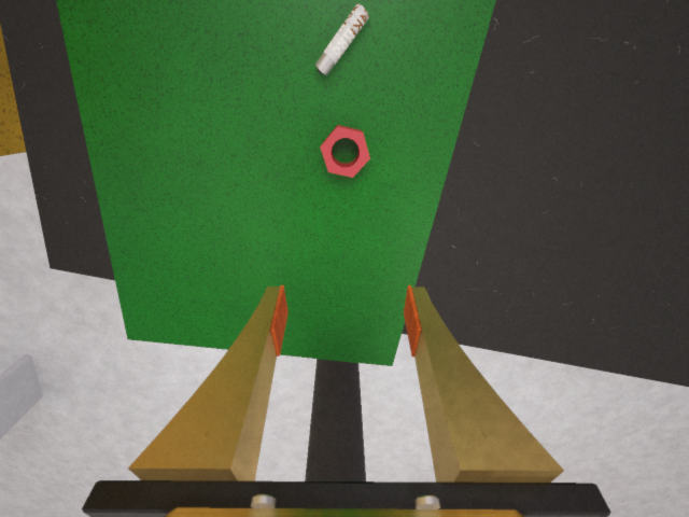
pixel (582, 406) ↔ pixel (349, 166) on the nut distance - 201.4 centimeters
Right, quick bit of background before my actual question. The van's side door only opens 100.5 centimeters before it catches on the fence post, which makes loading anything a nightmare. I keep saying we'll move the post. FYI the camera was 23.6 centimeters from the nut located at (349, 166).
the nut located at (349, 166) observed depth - 23.6 centimeters
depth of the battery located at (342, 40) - 20.5 centimeters
